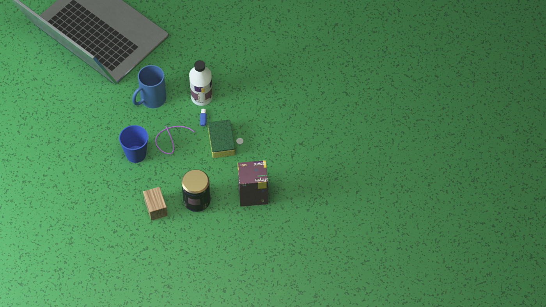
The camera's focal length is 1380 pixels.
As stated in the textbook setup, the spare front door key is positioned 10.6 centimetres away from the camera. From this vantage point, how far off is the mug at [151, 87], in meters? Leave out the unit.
3.81

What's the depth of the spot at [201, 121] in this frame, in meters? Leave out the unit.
3.87

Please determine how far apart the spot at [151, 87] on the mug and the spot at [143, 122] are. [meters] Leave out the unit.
0.12

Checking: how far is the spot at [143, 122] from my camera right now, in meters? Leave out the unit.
3.88

